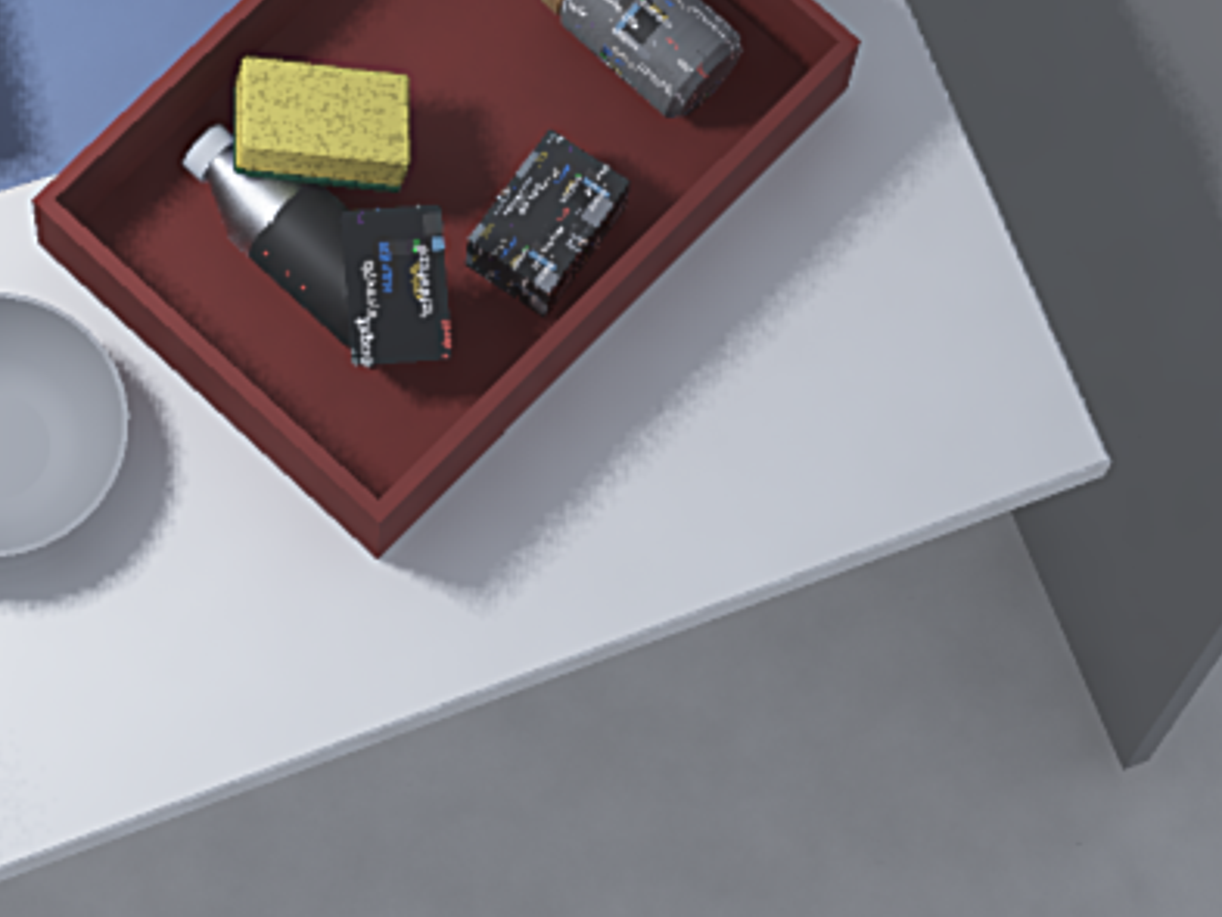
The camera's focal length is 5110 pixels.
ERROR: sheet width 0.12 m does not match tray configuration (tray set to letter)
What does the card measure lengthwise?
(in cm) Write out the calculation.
Depth ~ 274.3 cm
Opposite edges: (390, 211), (401, 363)
Size in pixels = sqrt((401 - 390)**2 + (363 - 211)**2) = 152 px
True size = depth * size in pixels / focal length = 274.3 * 152 / 5110 = 8.2 cm
